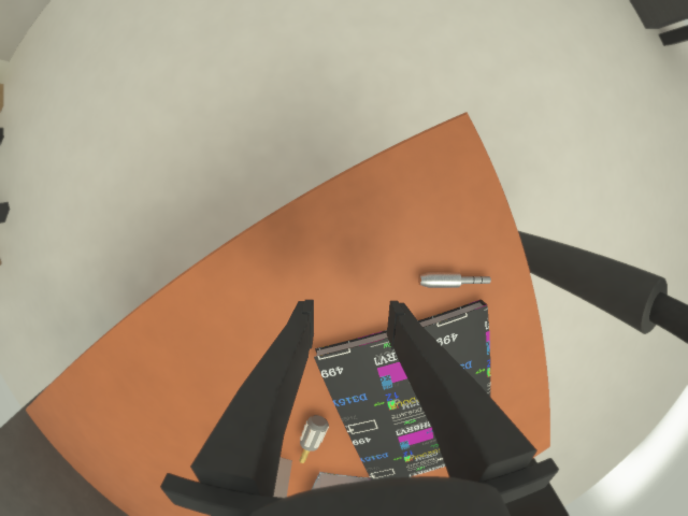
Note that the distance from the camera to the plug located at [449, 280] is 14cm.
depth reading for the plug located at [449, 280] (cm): 14
